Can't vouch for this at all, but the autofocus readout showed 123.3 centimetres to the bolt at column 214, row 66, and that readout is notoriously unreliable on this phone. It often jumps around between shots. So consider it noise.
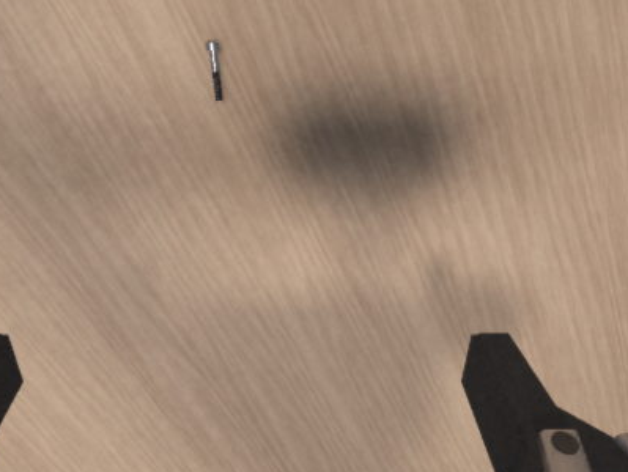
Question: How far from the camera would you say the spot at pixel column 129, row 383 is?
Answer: approx. 26.3 centimetres

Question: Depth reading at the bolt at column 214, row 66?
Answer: approx. 18.8 centimetres

